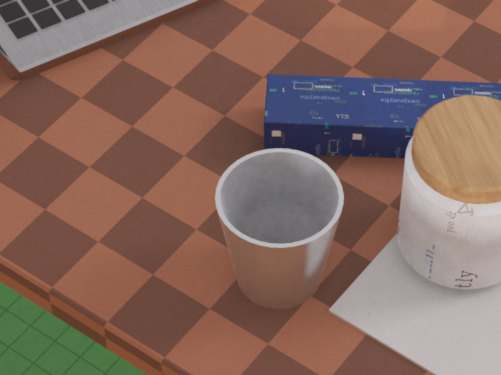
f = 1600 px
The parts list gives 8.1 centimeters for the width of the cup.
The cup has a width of 8.1 centimeters.
